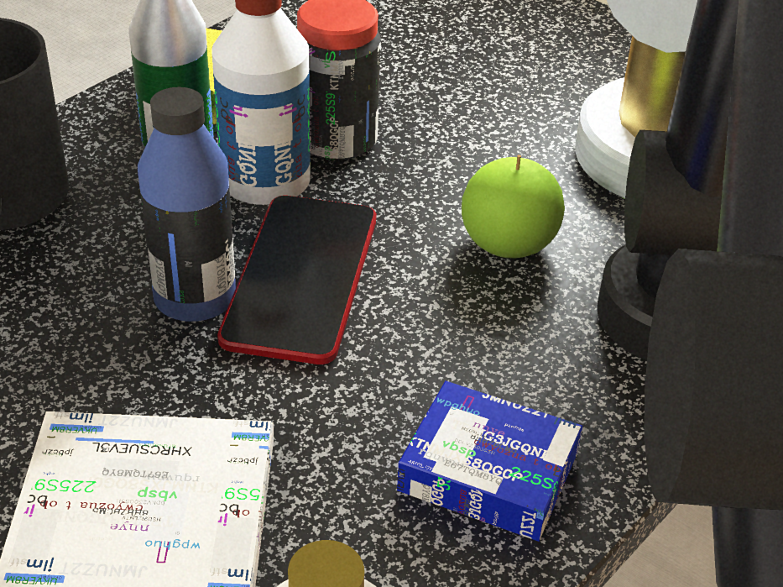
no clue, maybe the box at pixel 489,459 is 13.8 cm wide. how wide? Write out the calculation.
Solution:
Depth ≈ 68.6 cm
Edge pixels: (416, 431), (563, 484)
Size in pixels = √((563 − 416)² + (484 − 431)²) = 156 px
Focal length ≈ 1270 px
Real size = depth × size in pixels / focal length = 68.6 × 156 / 1270 = 8.4 cm
